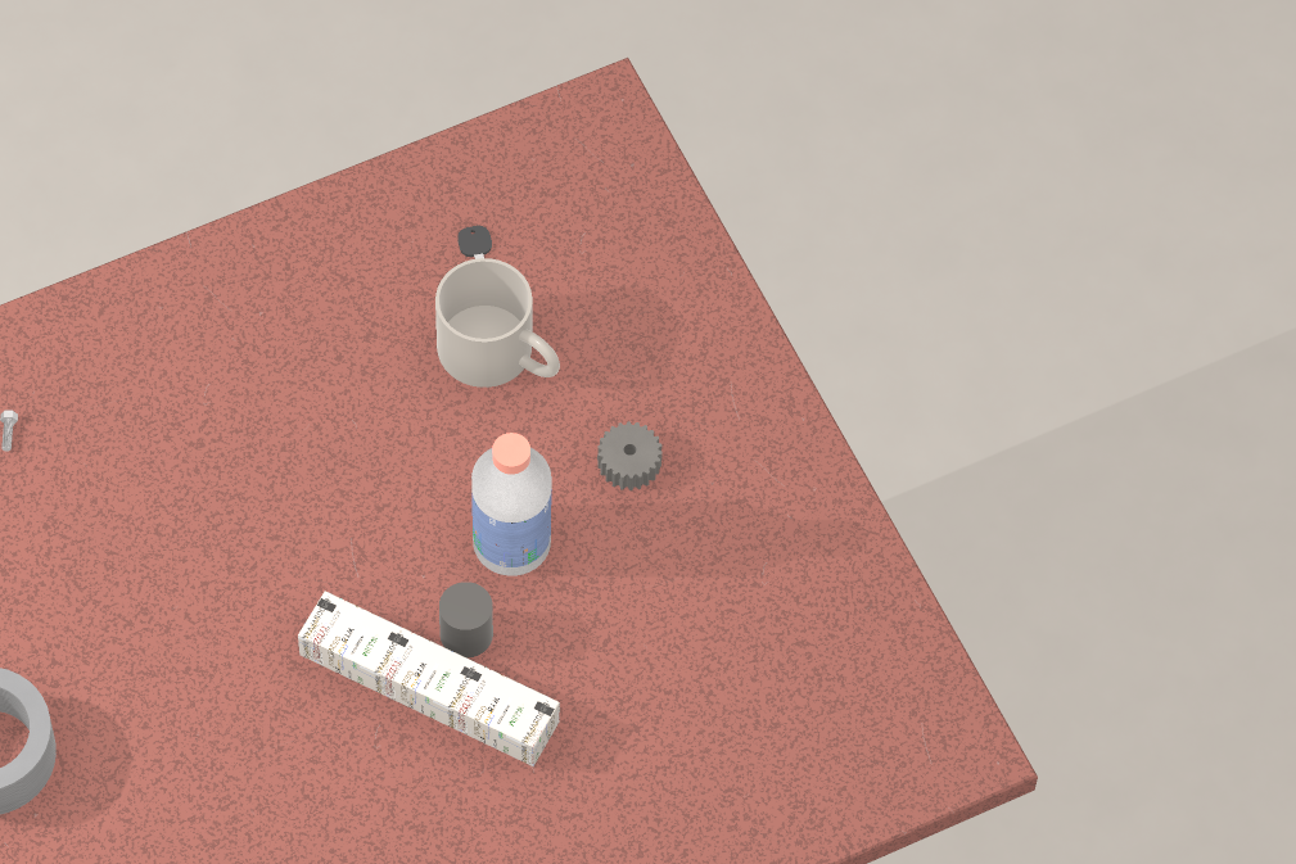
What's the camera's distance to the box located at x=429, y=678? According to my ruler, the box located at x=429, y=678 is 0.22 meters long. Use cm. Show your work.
Actual span ≈ 22.0 cm (as stated)
Edges: (307, 620), (550, 736)
Span in pixels = √((550 − 307)² + (736 − 620)²) = 269 px
Focal length ≈ 4530 px
Depth = focal length × actual span ÷ span in pixels = 4530 × 22.0 ÷ 269 = 370.5 cm
